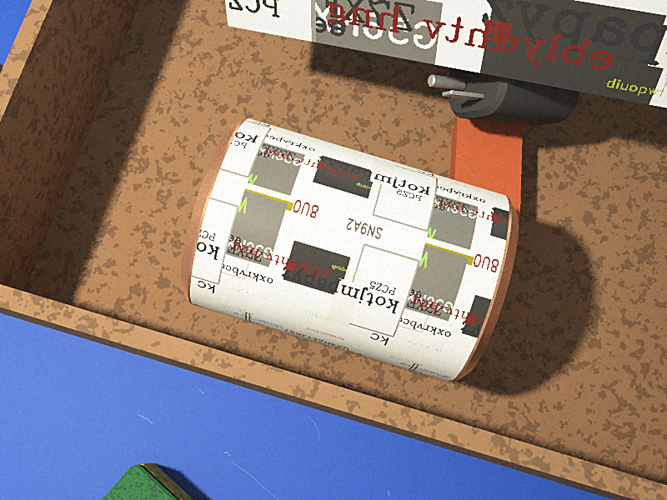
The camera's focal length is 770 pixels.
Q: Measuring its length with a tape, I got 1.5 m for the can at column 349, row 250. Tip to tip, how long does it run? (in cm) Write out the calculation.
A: 1.5 m can't be right, so I'll go by the picture.
Distance from the camera ≈ 25.8 cm
Opposite edges: (195, 204), (504, 297)
Size in the image = √((504 - 195)² + (297 - 204)²) = 323 px
Real size = distance from the camera × size in the image / focal length = 25.8 × 323 / 770 = 10.8 cm
